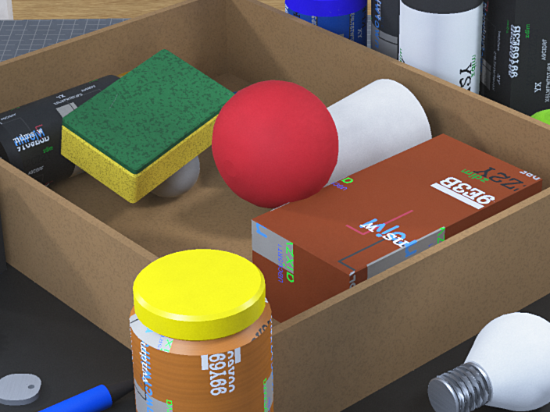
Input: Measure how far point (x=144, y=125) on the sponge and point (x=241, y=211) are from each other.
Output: 9.5 cm
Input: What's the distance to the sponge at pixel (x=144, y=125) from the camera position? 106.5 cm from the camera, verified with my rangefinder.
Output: 106.5 cm
